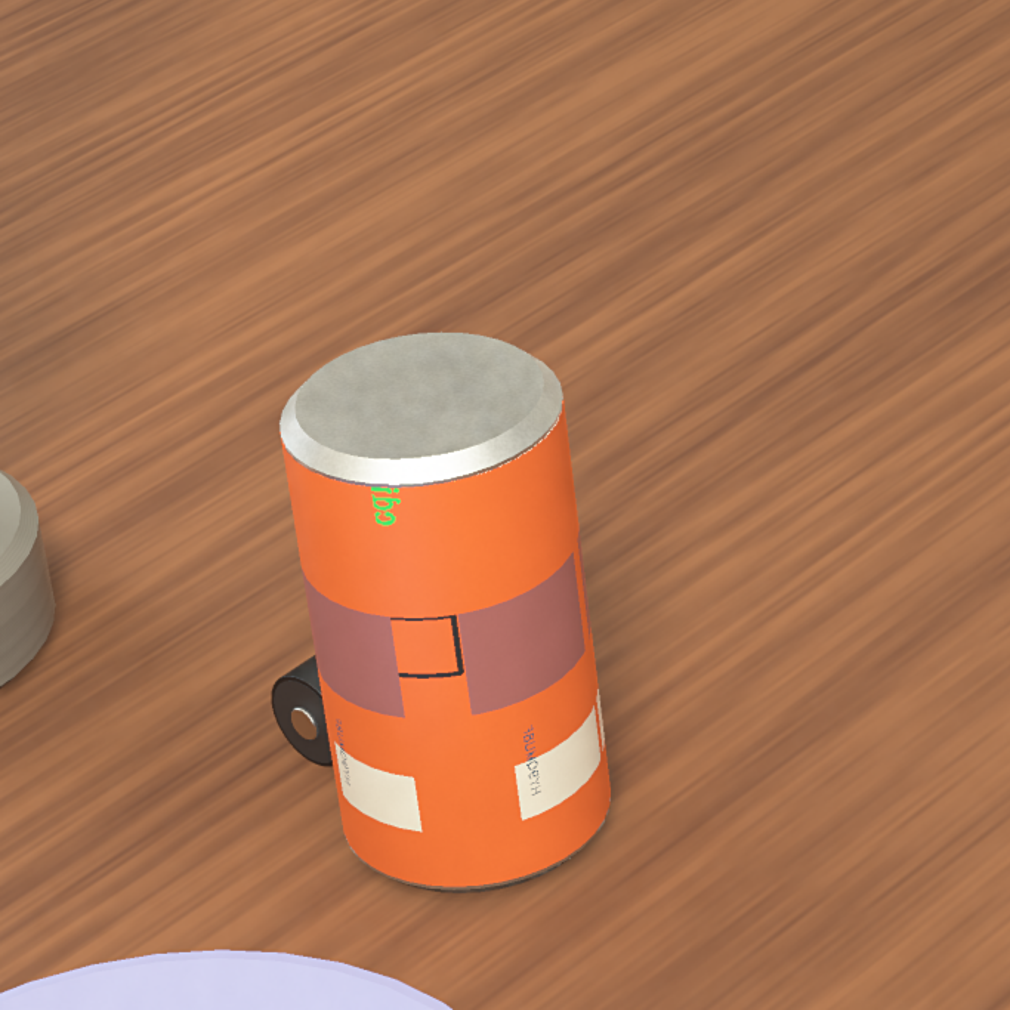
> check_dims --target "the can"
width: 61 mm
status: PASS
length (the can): 126 mm
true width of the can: 61 mm
